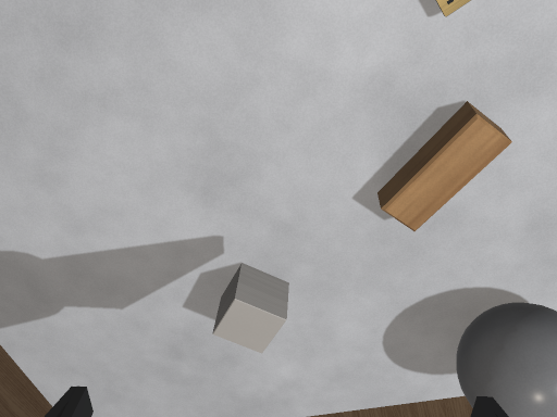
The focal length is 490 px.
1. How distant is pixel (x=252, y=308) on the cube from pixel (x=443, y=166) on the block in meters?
That's roughly 0.113 metres.
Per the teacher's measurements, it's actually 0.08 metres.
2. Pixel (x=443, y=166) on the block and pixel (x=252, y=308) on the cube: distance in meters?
No need to estimate: it's 0.08 metres.
